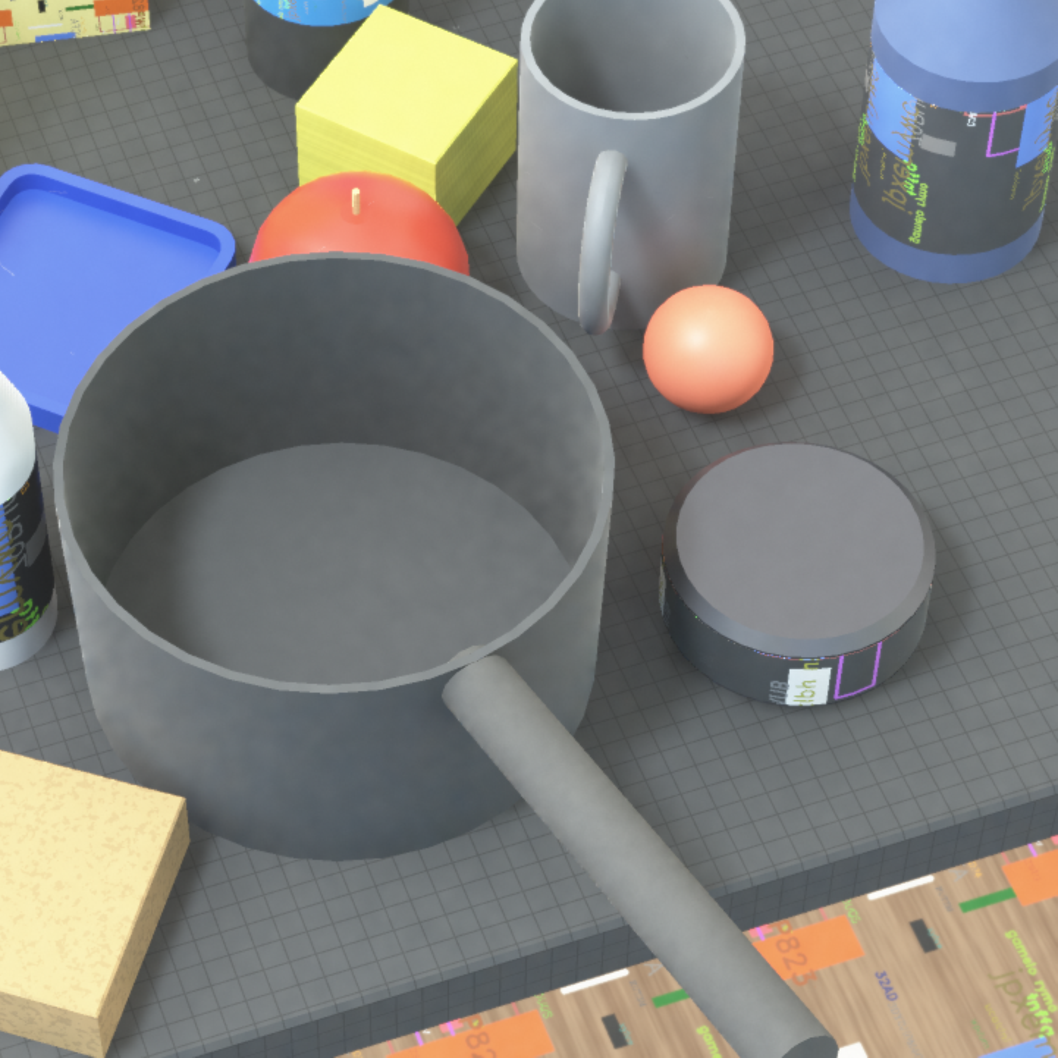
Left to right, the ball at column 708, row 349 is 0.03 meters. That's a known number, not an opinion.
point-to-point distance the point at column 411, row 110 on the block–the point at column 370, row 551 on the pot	0.12 meters
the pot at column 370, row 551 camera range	0.88 meters
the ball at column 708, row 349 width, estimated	0.03 meters
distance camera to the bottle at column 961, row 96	0.87 meters
